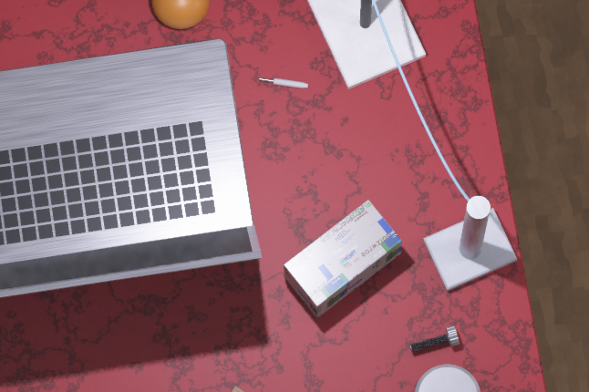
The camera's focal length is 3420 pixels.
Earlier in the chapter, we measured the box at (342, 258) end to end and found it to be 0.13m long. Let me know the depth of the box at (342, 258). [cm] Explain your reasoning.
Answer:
Real size = 13.0 cm (your figure)
Endpoints: (298, 293), (388, 223)
Apparent size = √((388 - 298)² + (293 - 223)²) = 114 px
Depth = focal length × real size / apparent size = 3420 × 13.0 / 114 = 390.0 cm
